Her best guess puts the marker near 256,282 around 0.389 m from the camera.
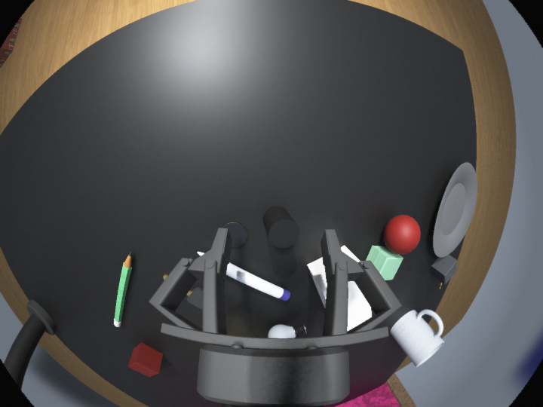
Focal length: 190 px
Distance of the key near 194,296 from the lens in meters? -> 0.174 m.
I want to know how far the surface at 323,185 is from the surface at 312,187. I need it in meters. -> 0.01 m.
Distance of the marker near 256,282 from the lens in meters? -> 0.171 m.
